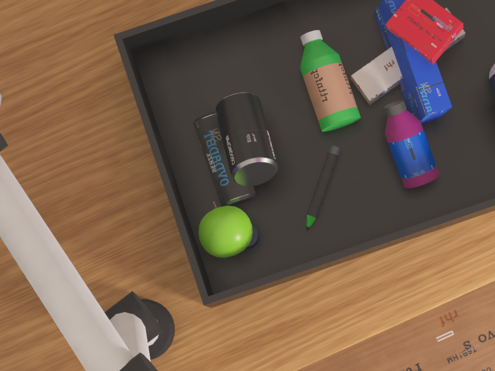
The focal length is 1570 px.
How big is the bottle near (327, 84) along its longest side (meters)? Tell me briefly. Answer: It comes to about 0.15 m.
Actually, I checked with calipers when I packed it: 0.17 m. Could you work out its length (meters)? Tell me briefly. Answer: 0.17 m.
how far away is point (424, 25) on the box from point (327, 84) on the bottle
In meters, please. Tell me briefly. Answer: 0.19 m
